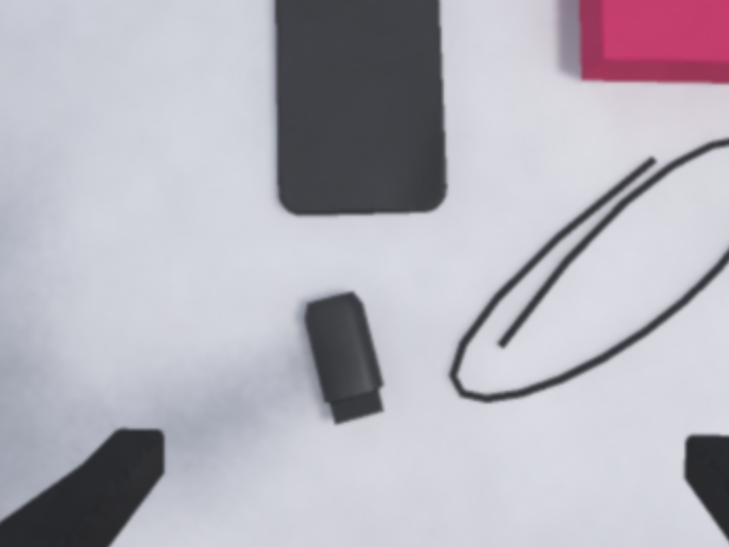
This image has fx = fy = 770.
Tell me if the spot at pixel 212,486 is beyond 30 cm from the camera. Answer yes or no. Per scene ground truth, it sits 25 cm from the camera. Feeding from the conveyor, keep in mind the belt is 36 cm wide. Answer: no
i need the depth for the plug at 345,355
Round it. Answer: about 24 cm
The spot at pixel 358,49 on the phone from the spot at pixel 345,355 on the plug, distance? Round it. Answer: about 10 cm
